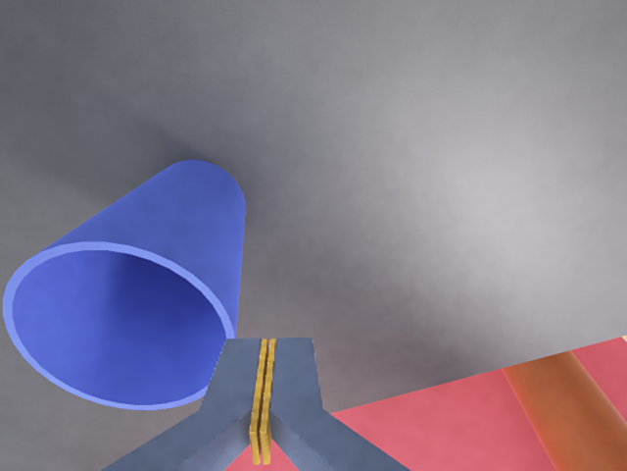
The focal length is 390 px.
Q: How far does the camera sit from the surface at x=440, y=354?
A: 30.4cm
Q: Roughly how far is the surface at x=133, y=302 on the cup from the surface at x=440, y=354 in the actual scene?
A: 22.6cm
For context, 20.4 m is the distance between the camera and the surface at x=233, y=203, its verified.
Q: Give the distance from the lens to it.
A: I think there's been a mix-up: it looks like 20.4cm, not 20.4 m.
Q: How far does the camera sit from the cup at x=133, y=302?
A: 19.4cm
